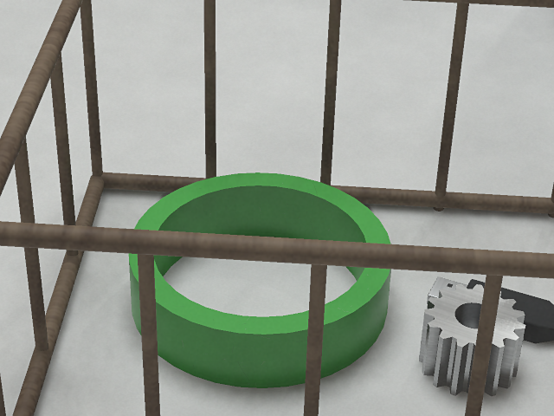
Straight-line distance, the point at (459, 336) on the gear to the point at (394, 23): 26.3cm.
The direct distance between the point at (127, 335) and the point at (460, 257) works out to 15.8cm.
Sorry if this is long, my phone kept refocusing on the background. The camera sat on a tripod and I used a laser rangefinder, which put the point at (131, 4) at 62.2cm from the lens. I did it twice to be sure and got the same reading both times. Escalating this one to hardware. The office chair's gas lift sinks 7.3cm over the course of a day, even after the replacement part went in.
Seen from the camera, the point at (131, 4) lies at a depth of 62.2cm.
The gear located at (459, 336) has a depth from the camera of 39.8cm.
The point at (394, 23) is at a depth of 61.2cm.
